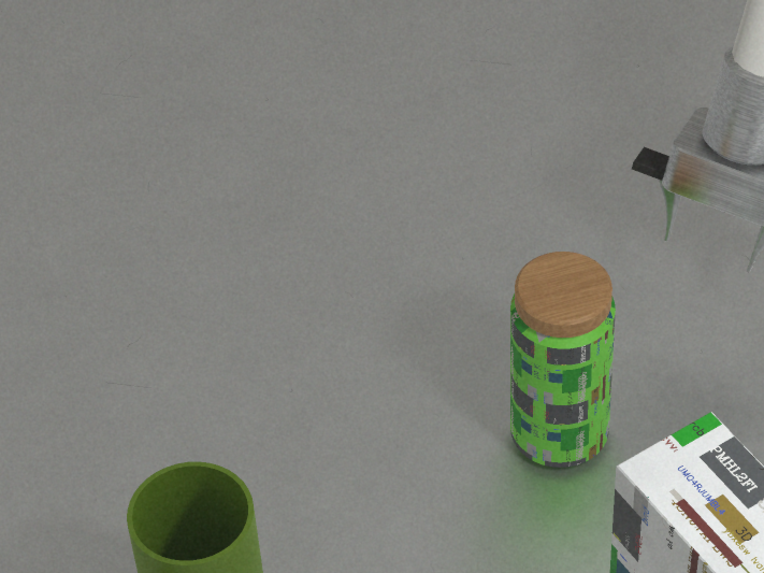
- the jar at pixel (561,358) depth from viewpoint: 1.37 m
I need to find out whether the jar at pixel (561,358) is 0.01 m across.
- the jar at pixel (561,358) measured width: 0.06 m
